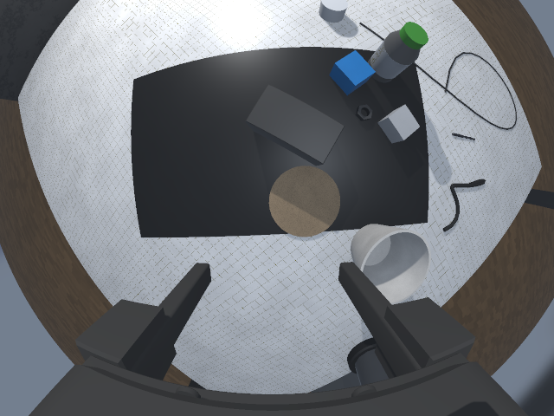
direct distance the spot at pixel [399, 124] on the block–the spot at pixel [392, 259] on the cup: 180mm
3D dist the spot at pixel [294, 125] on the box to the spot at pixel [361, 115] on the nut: 104mm
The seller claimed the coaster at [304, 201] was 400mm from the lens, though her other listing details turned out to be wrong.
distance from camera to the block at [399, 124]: 227mm
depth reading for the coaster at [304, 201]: 278mm
